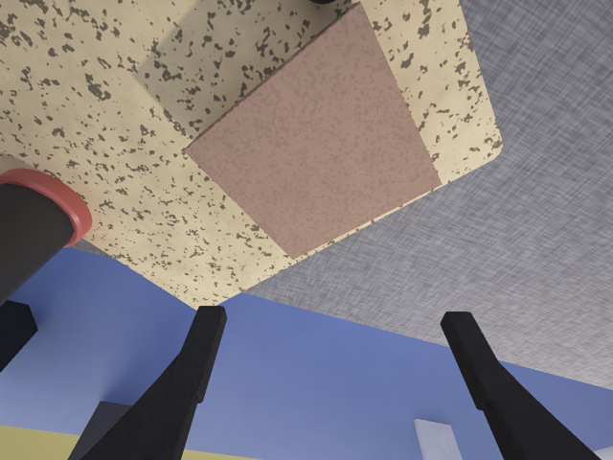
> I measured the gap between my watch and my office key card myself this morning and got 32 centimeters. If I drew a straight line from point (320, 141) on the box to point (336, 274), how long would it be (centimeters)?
19.6 centimeters
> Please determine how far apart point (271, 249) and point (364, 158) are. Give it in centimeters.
16.5 centimeters
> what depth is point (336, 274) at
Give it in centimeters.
35.5 centimeters
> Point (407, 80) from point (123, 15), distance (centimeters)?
21.6 centimeters
